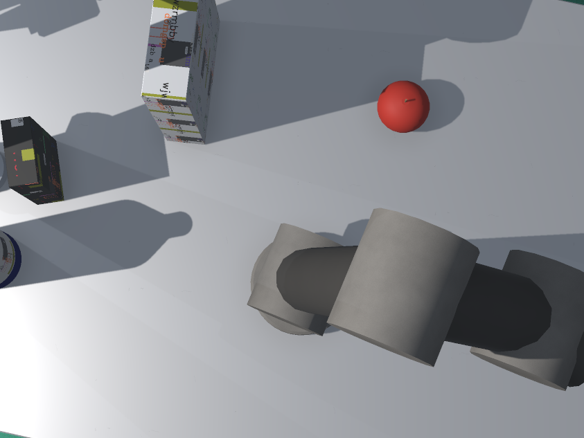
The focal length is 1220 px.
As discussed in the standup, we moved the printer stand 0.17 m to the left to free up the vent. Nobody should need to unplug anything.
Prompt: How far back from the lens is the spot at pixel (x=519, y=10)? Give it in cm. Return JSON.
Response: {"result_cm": 179}

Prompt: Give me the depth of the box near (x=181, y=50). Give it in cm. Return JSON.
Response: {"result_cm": 148.1}

